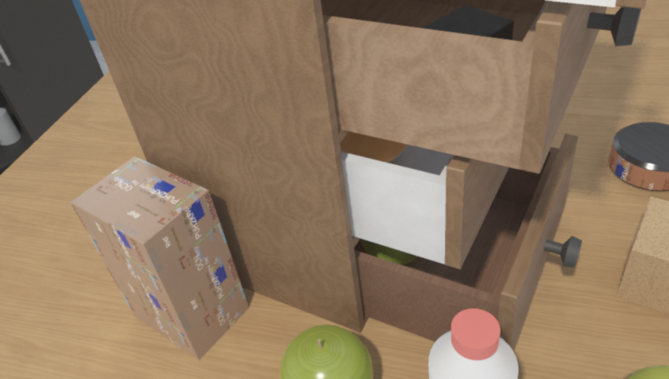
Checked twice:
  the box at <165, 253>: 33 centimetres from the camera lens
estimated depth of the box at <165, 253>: 33 centimetres
